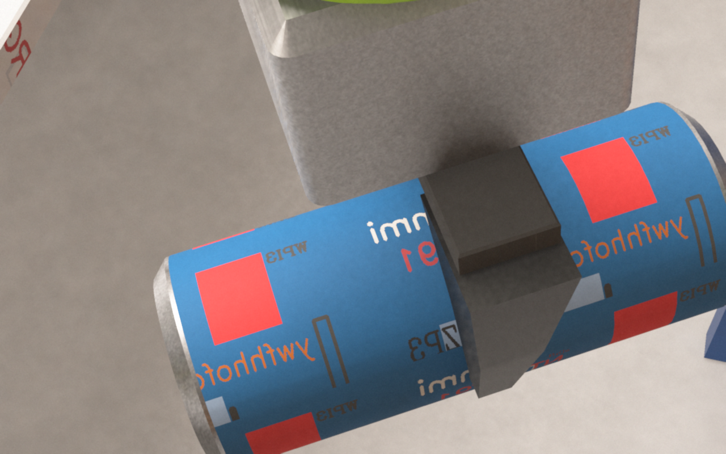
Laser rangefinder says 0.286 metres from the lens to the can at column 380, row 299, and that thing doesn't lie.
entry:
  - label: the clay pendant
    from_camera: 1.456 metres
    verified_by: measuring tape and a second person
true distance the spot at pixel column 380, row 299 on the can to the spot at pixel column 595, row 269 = 0.054 metres
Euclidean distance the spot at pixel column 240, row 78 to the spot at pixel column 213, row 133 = 0.125 metres
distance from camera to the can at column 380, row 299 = 0.286 metres
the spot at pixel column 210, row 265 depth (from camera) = 0.295 metres
